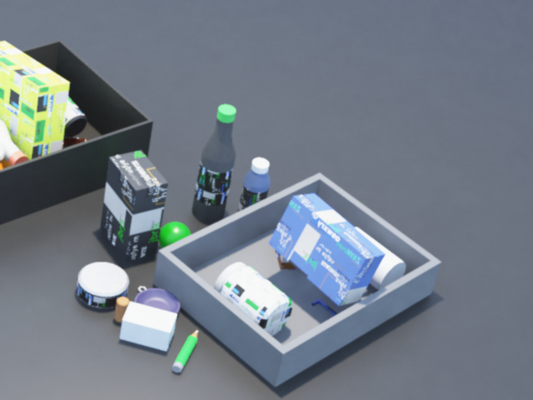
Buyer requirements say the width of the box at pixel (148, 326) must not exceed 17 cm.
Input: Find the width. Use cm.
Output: 8
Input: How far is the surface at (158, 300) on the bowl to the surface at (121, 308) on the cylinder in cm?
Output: 9
